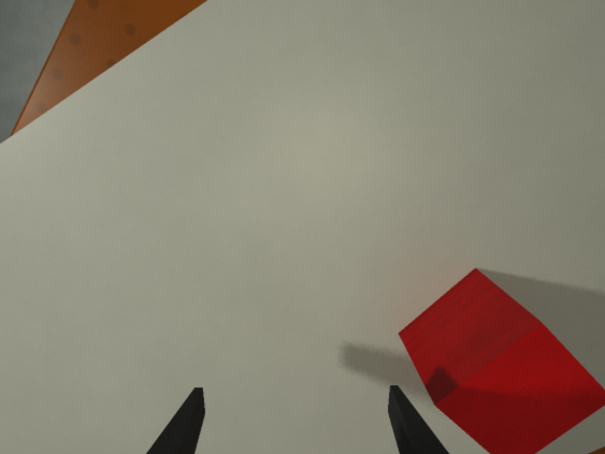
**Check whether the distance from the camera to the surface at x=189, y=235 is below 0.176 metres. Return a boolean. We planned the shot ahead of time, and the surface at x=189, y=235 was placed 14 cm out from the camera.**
true

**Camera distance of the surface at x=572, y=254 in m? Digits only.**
0.149

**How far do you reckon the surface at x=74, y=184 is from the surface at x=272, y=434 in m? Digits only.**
0.132

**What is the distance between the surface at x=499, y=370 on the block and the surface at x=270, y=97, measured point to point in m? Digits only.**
0.113

